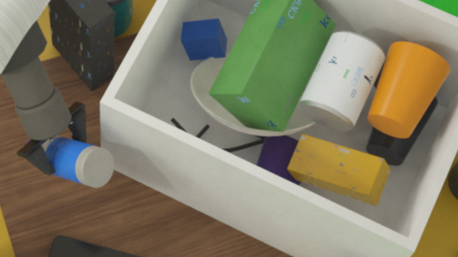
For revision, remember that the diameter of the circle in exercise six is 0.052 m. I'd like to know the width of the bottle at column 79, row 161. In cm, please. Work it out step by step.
Distance ≈ 147.5 cm
Opposite edges: (71, 180), (82, 142)
Apparent size = √((82 - 71)² + (180 - 142)²) = 40 px
Focal length ≈ 1220 px
Actual size = distance × apparent size / focal length = 147.5 × 40 / 1220 = 4.8 cm
